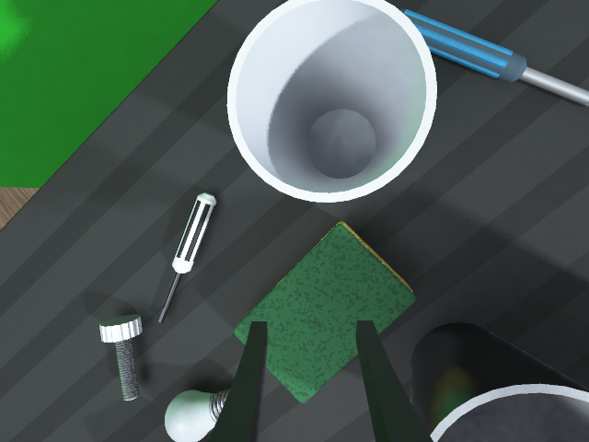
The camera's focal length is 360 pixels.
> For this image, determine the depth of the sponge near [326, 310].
The distance between the lens and the sponge near [326, 310] is 7.7 inches.
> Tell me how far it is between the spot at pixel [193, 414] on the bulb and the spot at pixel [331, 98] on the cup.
Measured in 3D, the distance from the spot at pixel [193, 414] on the bulb to the spot at pixel [331, 98] on the cup is 7.8 inches.
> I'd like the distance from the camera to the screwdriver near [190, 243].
In camera coordinates, the screwdriver near [190, 243] has a depth of 8.8 inches.
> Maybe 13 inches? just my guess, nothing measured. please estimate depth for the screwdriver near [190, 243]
The z-distance from the camera to the screwdriver near [190, 243] is 8.8 inches.
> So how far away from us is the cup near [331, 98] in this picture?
The scene depth at the cup near [331, 98] is 7.6 inches.
